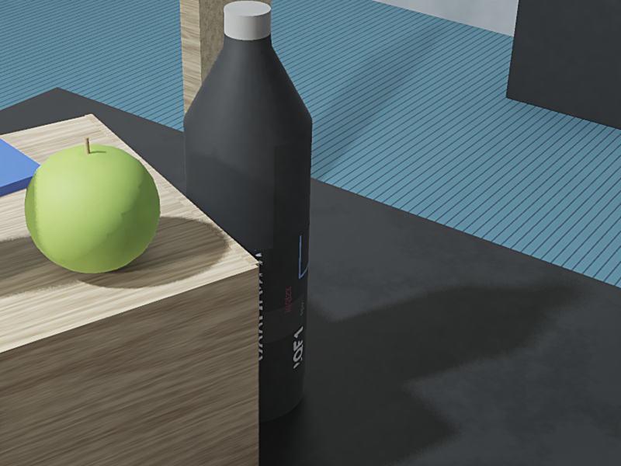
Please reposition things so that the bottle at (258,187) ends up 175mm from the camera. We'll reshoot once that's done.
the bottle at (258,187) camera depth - 677mm
